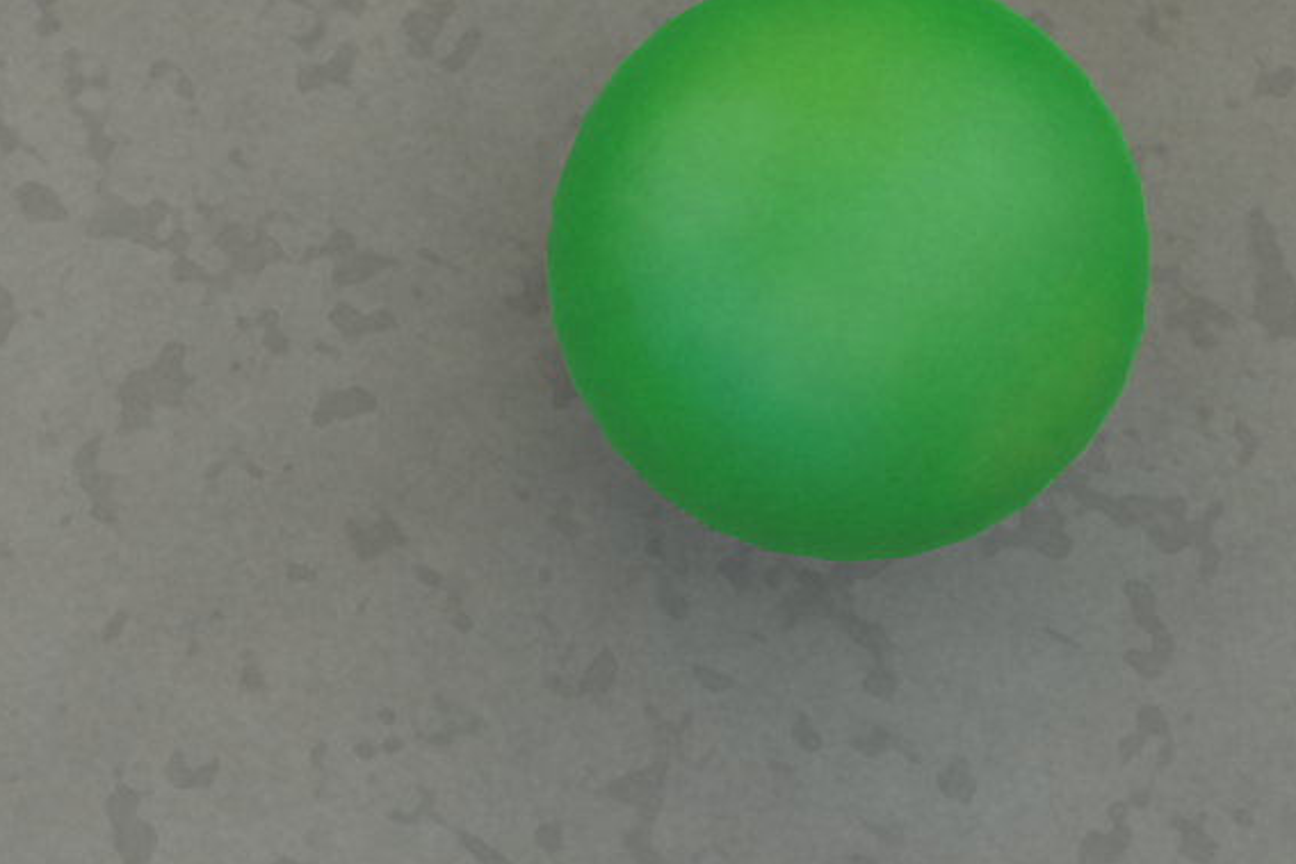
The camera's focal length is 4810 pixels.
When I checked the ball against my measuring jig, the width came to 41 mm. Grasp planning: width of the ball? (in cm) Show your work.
Actual span ≈ 4.1 cm (from the question)
So the width is 4.1 cm.
